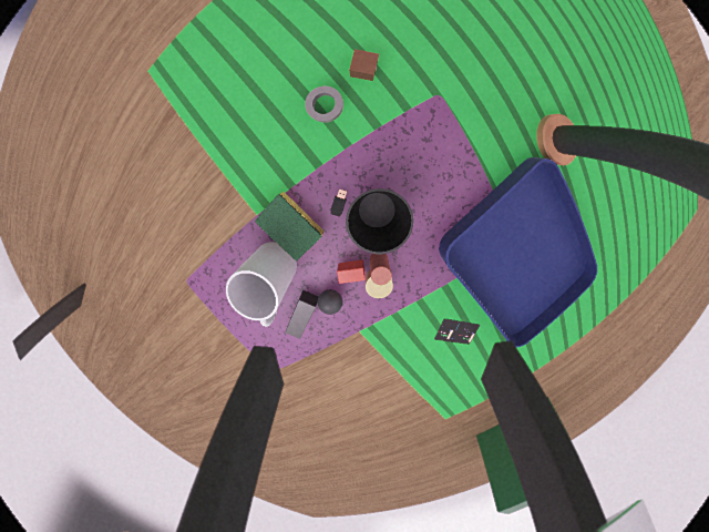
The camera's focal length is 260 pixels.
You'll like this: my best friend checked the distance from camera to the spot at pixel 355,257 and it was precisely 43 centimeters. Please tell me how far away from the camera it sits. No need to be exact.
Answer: 43 centimeters
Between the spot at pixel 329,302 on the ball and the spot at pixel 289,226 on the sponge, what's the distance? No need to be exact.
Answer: 14 centimeters
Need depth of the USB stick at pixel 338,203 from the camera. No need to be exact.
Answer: 39 centimeters
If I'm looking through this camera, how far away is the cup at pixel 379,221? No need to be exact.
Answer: 40 centimeters
